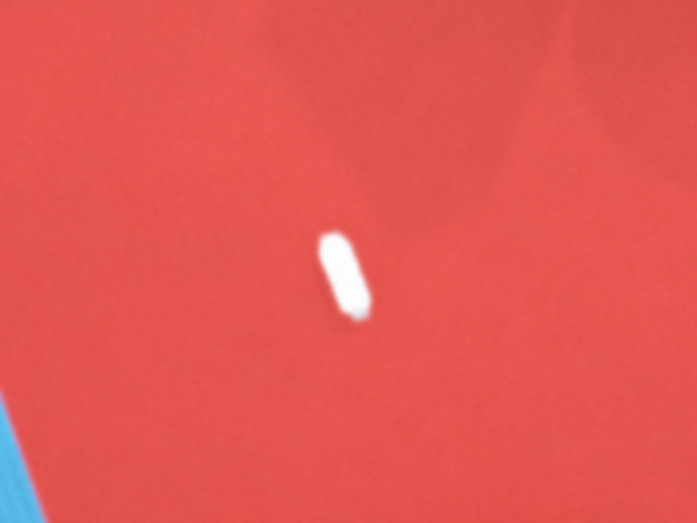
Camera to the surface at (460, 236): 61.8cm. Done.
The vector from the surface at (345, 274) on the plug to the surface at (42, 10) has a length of 19.7cm.
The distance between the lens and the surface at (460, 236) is 61.8cm.
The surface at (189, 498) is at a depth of 75.2cm.
